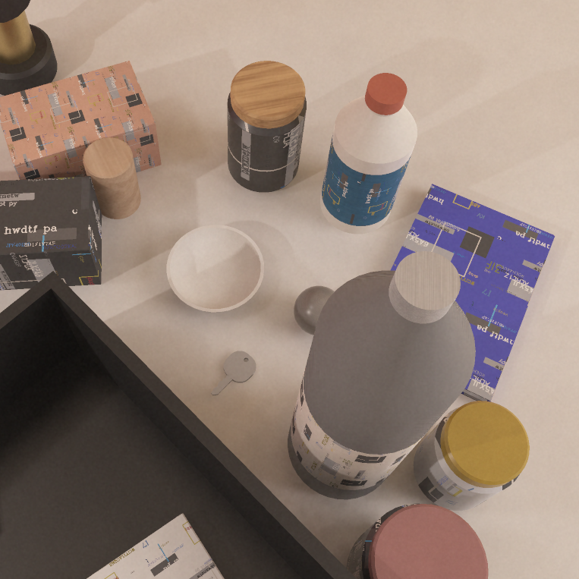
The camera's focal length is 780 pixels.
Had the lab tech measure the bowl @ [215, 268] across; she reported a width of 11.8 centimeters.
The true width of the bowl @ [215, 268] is 11.8 centimeters.
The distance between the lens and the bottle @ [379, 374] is 54.5 centimeters.
